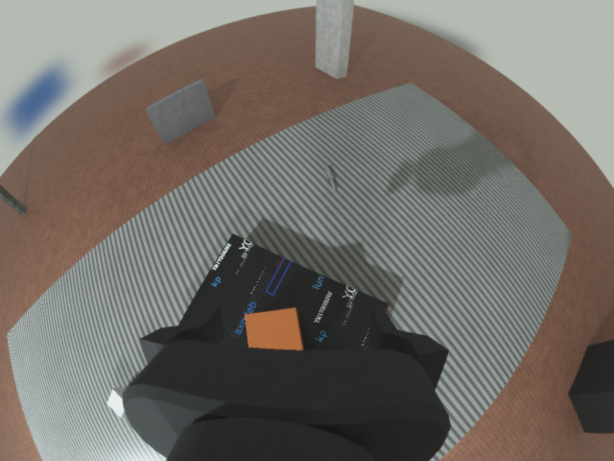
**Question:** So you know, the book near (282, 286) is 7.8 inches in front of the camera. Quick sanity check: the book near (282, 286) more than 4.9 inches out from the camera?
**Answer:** yes

